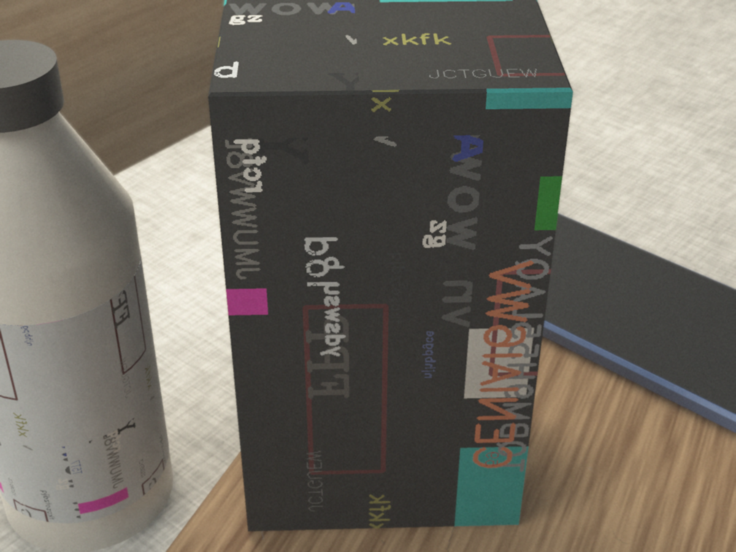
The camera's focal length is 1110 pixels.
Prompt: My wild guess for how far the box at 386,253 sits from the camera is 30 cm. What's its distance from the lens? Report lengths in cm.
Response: 31.2 centimetres

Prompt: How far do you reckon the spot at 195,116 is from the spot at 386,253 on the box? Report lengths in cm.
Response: 42.4 centimetres

